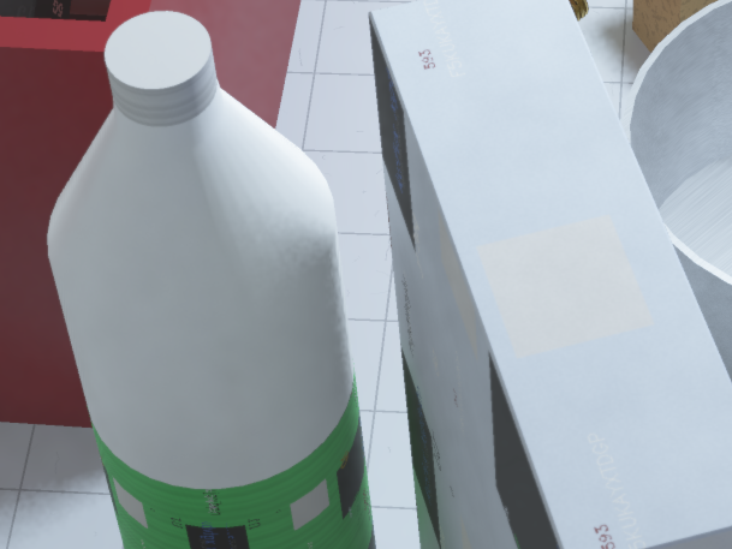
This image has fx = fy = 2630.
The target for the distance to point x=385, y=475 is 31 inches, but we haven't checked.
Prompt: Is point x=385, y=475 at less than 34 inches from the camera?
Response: Nope.

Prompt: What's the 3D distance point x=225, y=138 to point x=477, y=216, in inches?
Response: approx 4 inches

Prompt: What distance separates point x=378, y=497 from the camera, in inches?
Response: That's 40 inches.

